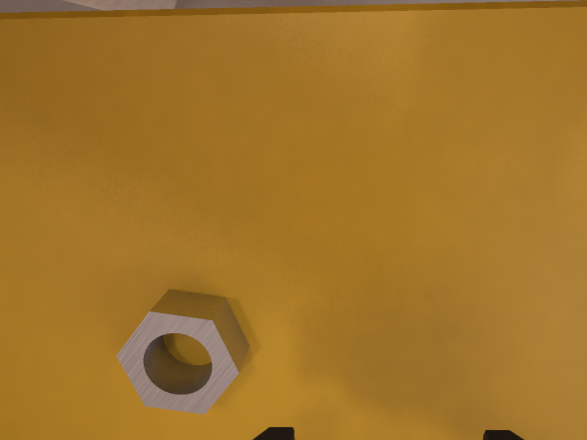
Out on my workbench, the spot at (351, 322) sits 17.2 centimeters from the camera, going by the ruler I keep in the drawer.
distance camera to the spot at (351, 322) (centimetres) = 17.2
